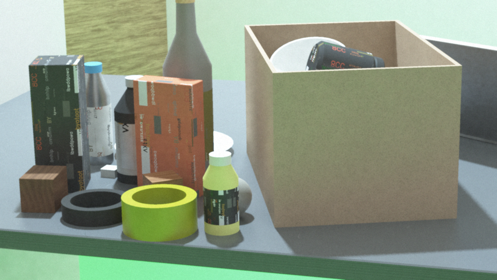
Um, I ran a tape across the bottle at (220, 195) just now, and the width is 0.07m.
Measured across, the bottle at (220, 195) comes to 0.07m.
